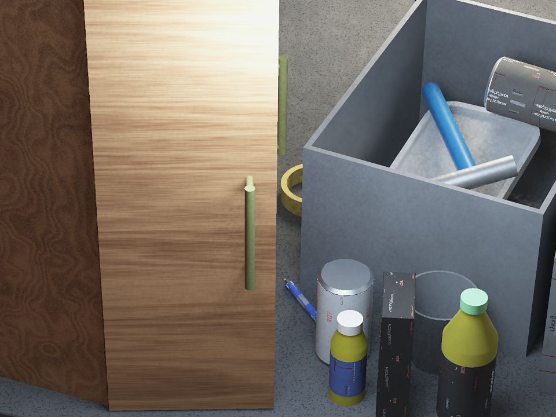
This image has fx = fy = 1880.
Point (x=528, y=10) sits 2.9 m from the camera.
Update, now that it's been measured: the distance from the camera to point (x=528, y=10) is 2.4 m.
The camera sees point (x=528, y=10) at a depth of 2.4 m.
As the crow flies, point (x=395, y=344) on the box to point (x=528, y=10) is 0.8 m.
